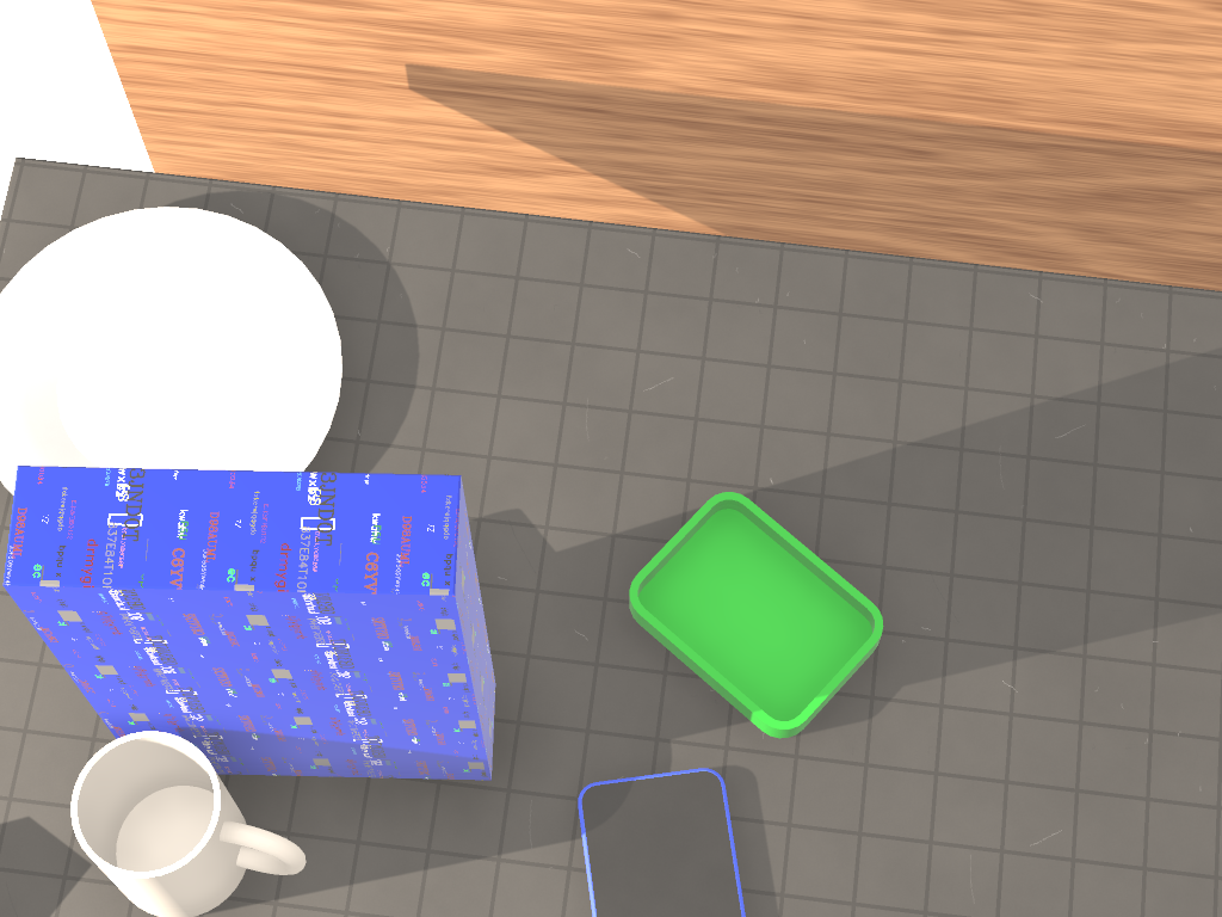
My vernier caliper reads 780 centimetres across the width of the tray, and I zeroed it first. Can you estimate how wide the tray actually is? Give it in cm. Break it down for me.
780 centimetres can't be right, so I'll go by the picture.
Depth ≈ 124.1 cm
Edges: (671, 540), (840, 687)
Size in pixels = √((840 − 671)² + (687 − 540)²) = 224 px
Focal length ≈ 2420 px
Real size = depth × size in pixels ÷ focal length = 124.1 × 224 ÷ 2420 = 11.5 cm
